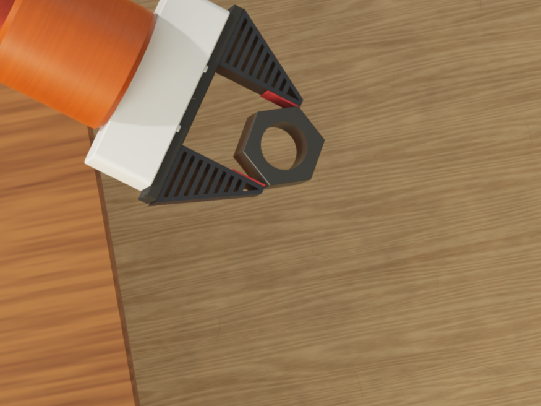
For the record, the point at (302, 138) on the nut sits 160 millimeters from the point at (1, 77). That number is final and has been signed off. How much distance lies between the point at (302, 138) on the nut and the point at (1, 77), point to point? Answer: 160 millimeters
